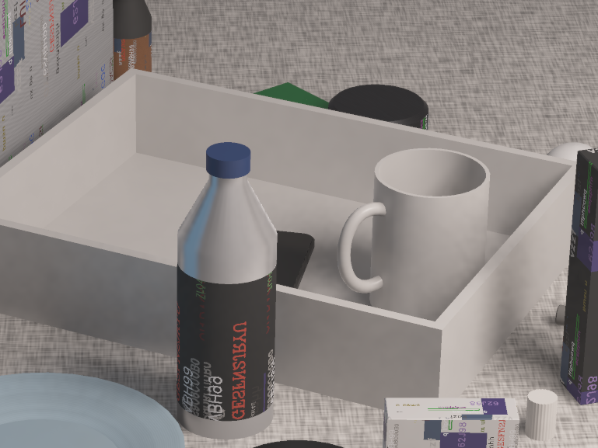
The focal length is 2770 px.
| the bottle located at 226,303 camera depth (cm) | 187 |
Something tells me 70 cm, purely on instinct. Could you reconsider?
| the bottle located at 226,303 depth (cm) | 187 |
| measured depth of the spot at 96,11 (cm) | 232 |
